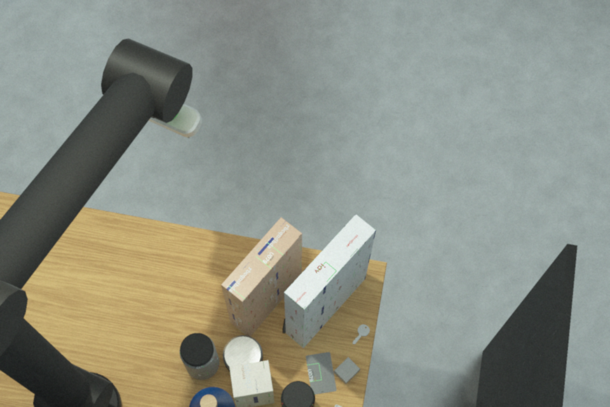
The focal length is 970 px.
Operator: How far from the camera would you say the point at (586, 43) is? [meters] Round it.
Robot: 3.2
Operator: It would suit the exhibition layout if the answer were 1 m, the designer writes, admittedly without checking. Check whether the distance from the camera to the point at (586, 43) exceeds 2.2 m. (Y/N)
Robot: Y
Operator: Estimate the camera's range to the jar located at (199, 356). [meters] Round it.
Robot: 2
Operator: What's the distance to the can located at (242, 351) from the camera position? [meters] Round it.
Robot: 2.1
